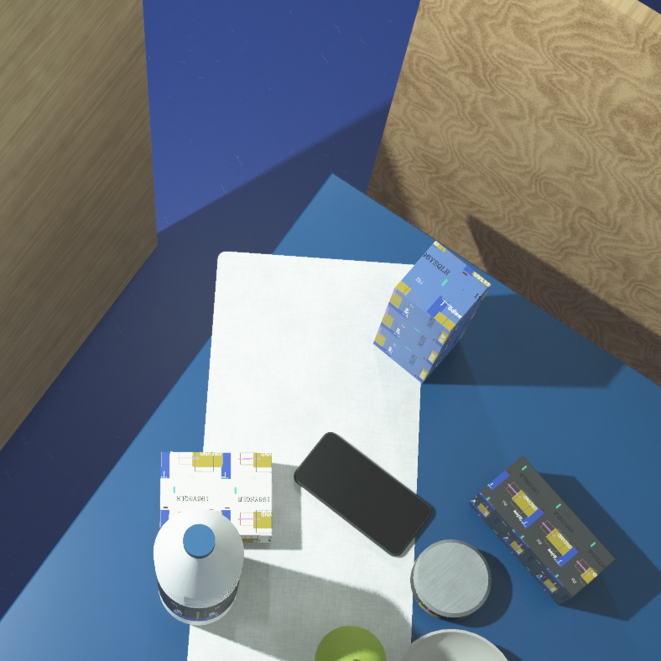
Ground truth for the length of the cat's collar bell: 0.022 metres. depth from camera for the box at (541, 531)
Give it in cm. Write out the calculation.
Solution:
True size ≈ 14.6 cm
Opposite edges: (495, 478), (587, 583)
Size in pixels = √((587 − 495)² + (583 − 478)²) = 140 px
Focal length ≈ 1600 px
Depth = focal length × true size ÷ size in pixels = 1600 × 14.6 ÷ 140 = 166.9 cm
